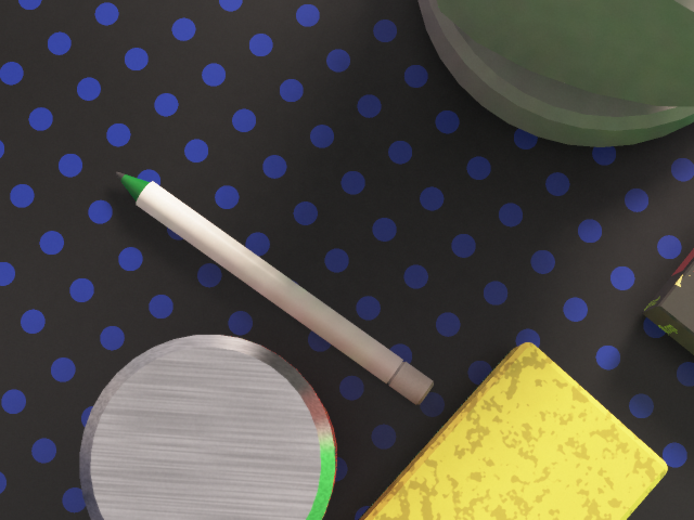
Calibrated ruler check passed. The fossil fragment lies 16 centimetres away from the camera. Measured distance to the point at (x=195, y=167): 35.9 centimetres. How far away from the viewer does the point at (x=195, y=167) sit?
The camera is separated from the point at (x=195, y=167) by 35.9 centimetres.
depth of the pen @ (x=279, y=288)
The camera sees the pen @ (x=279, y=288) at a depth of 34.7 centimetres.
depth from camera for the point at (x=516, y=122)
Along the camera's viewing axis, the point at (x=516, y=122) is 35.4 centimetres out.
